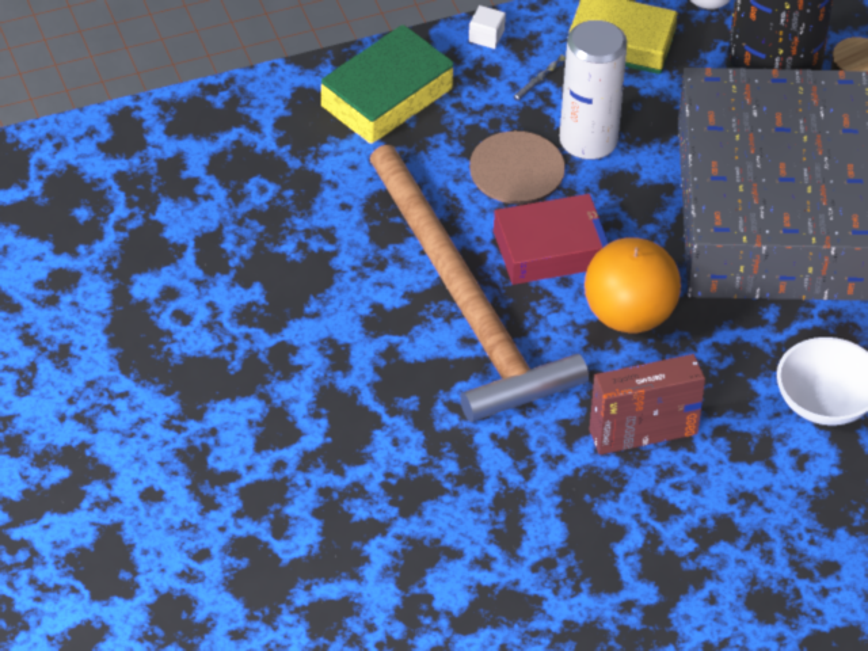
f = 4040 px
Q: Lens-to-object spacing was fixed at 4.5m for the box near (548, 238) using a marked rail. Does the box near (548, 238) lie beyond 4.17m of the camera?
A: Yes
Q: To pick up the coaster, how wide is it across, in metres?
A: 0.11m wide.
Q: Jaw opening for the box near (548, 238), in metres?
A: 0.12m wide.
